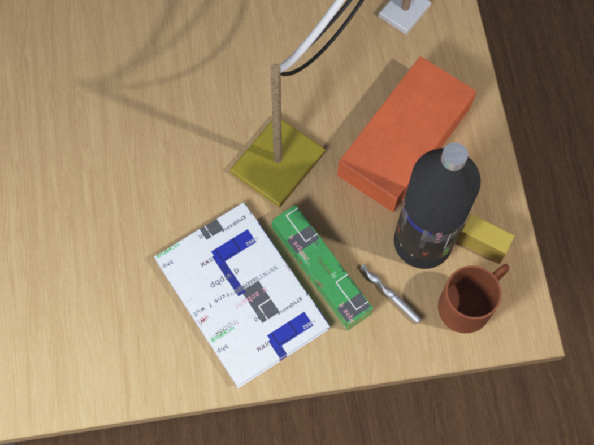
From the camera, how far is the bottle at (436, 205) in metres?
1.28 metres

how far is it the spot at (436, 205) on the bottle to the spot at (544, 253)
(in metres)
1.11 metres

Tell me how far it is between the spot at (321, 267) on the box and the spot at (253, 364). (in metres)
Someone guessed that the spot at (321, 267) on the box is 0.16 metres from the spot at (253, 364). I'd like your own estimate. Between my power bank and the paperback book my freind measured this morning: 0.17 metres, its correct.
0.17 metres

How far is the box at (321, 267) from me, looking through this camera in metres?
1.46 metres

